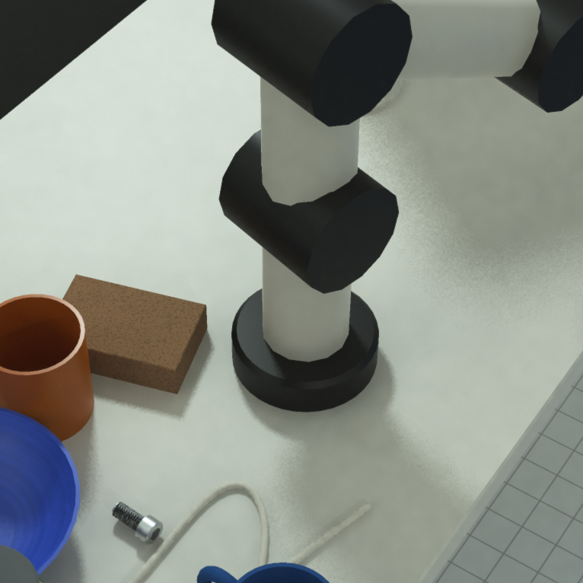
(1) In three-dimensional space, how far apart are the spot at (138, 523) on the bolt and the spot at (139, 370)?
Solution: 13.5 cm.
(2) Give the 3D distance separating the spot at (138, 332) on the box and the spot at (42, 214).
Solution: 18.6 cm.
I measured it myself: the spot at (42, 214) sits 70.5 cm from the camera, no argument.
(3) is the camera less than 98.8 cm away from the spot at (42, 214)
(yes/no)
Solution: Yes.
